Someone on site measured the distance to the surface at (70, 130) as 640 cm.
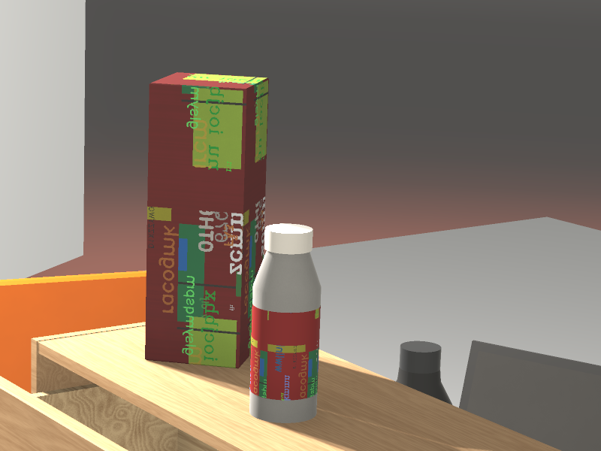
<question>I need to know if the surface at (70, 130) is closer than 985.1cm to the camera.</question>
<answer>Yes.</answer>
